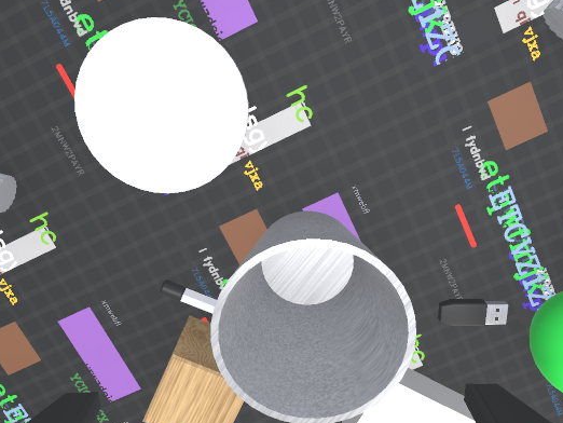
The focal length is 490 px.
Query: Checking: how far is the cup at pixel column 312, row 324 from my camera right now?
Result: 25.4 cm
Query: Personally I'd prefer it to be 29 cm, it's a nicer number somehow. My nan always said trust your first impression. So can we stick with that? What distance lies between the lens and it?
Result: 25.4 cm
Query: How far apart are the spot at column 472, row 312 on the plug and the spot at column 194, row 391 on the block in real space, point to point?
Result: 15.2 cm
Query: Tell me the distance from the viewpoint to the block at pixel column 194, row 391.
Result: 24.2 cm
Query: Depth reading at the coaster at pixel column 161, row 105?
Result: 24.2 cm
